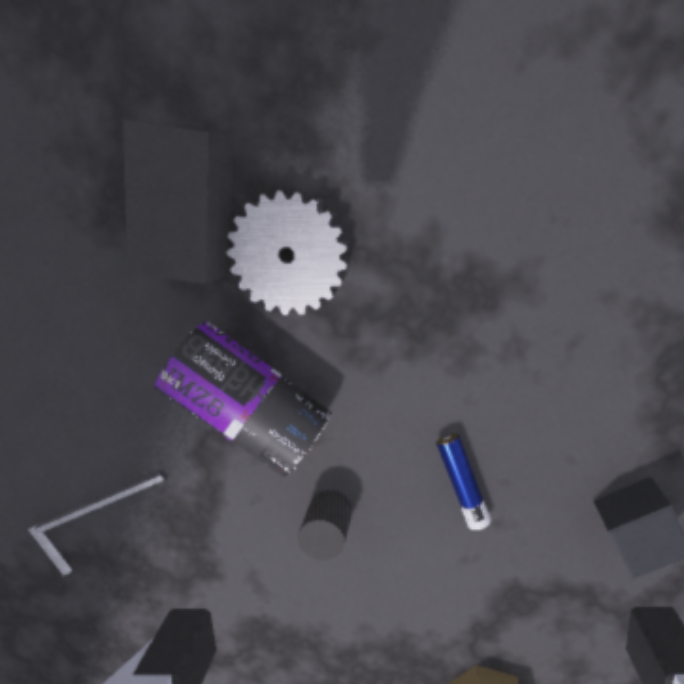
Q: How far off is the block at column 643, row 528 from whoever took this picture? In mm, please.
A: 219 millimeters.
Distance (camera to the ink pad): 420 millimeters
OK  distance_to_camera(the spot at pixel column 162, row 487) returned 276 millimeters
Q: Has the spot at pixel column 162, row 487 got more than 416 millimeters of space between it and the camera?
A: no
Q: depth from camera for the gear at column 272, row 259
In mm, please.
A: The depth is 228 millimeters.
